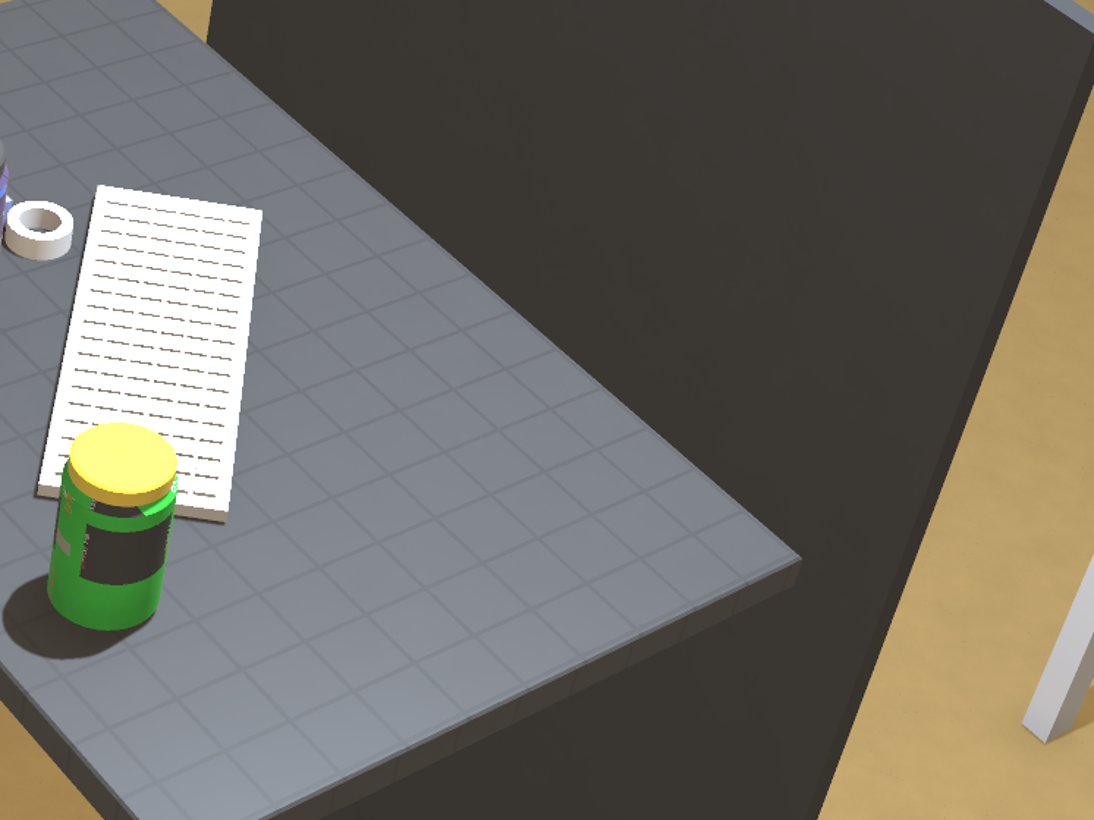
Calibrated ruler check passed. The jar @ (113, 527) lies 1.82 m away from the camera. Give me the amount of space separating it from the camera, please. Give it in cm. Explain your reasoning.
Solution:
Distance = 182.0 cm, as given
No estimate is needed, so the answer is 182.0 cm.
